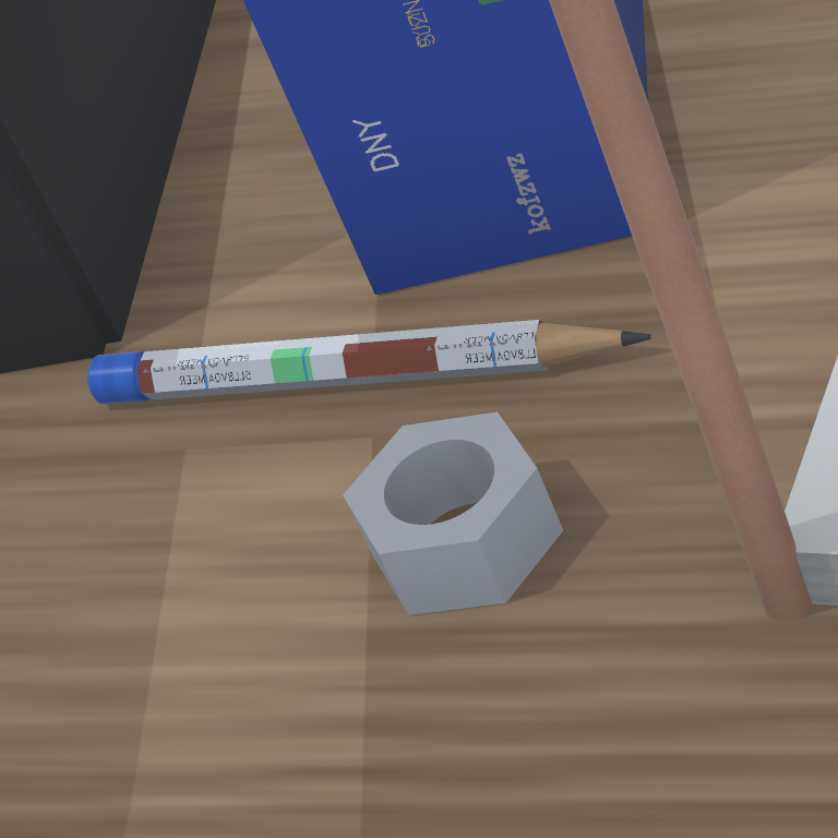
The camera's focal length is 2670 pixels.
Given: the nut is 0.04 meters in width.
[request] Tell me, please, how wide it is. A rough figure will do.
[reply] 0.04 meters
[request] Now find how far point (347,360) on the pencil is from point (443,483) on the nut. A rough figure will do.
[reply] 0.05 meters
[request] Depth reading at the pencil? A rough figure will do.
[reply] 0.64 meters
